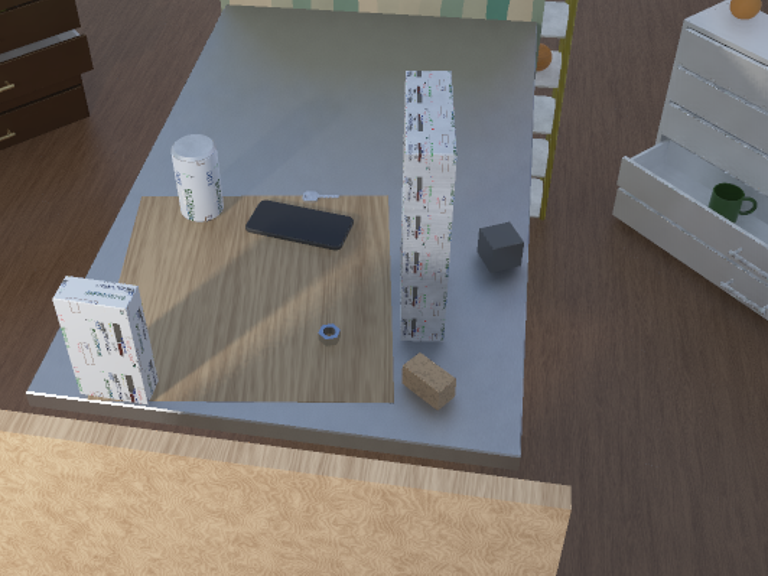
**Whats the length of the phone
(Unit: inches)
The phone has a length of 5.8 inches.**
5.8 inches.

